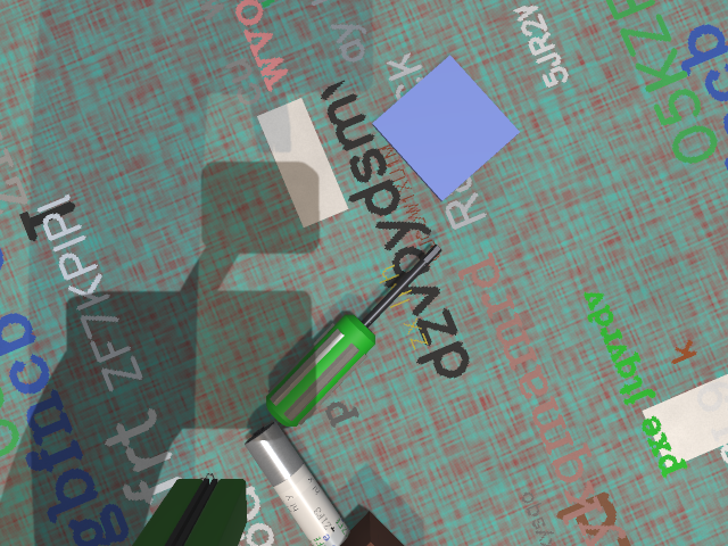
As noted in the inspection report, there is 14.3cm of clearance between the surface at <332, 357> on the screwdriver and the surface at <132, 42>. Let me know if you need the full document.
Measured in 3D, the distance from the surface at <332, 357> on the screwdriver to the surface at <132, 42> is 14.3cm.
